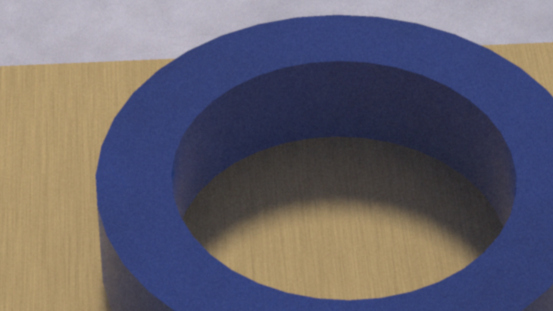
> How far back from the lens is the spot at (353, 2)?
197 cm.
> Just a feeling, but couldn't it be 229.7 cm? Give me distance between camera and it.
197 cm.
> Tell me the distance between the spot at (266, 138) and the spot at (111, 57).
136.6 cm.
